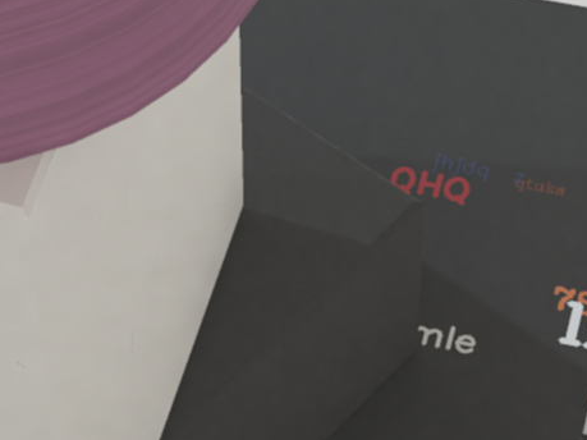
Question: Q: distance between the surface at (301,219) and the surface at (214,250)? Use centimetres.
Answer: ~1.7cm

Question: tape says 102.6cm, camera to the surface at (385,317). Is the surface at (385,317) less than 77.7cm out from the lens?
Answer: Nope

